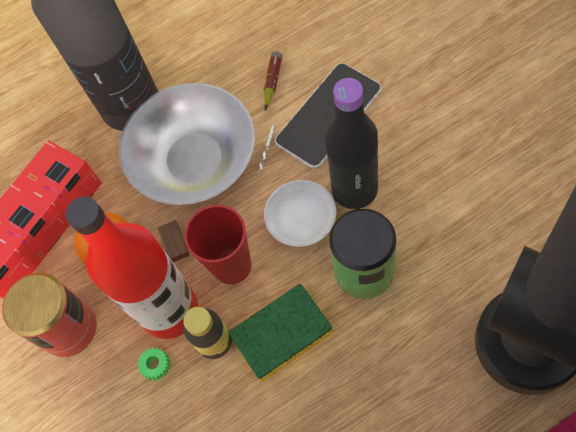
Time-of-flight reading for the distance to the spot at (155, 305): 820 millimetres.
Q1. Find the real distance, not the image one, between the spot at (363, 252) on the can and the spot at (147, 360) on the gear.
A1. 297 millimetres

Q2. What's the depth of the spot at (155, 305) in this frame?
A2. 820 millimetres

